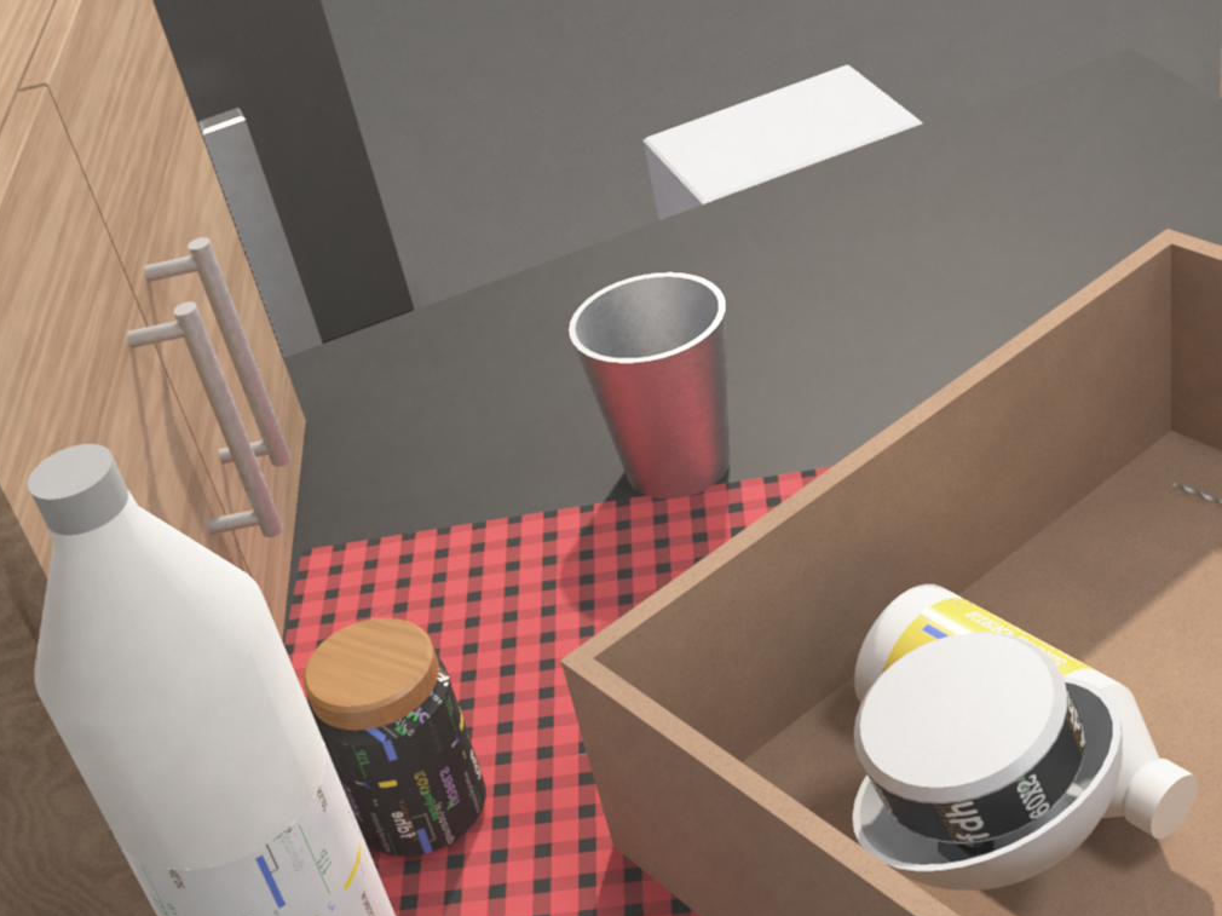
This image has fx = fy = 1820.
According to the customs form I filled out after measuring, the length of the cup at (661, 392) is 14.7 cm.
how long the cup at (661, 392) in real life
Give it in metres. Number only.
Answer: 0.147
